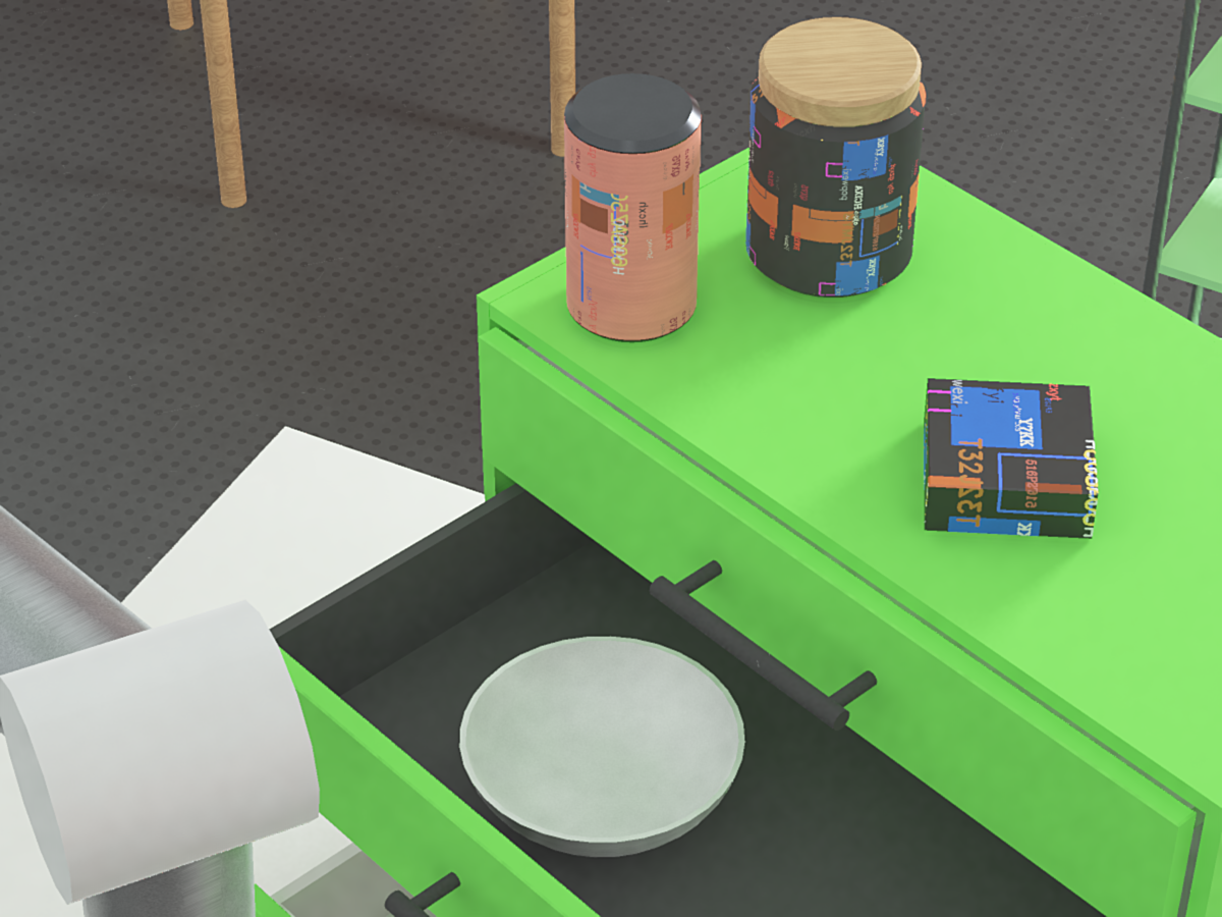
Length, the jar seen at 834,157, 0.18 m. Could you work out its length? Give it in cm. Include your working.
Physical size ≈ 18.0 cm (given)
No estimate is needed, so the answer is 18.0 cm.
